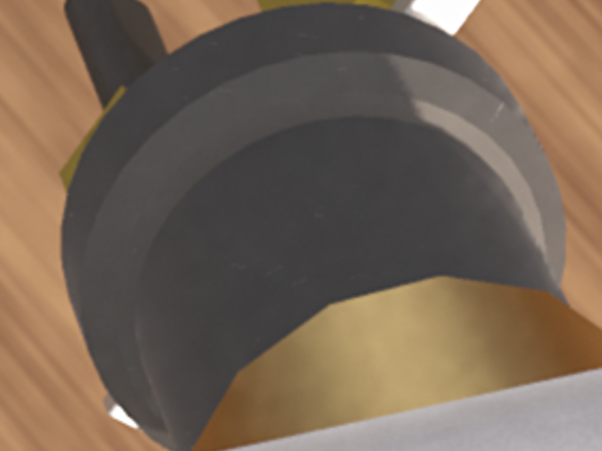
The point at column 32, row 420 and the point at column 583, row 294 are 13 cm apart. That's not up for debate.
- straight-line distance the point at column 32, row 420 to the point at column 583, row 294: 13 cm
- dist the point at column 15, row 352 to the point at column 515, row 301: 44.4 cm
